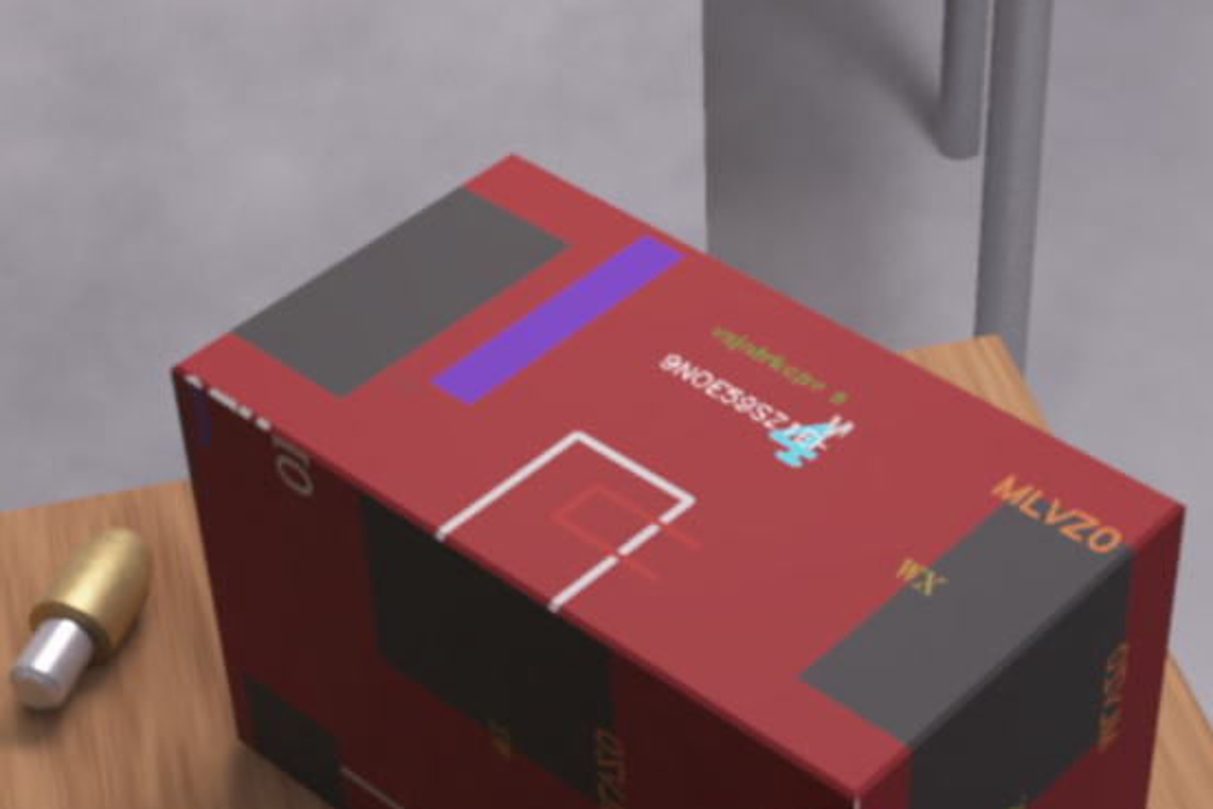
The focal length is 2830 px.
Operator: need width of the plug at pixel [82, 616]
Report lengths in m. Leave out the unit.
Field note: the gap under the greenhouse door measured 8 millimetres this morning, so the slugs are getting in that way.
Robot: 0.014
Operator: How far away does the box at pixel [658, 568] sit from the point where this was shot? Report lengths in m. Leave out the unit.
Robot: 0.377
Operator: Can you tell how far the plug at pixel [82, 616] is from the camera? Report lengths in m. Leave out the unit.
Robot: 0.468
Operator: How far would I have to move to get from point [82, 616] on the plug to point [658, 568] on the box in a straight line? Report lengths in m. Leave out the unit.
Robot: 0.133
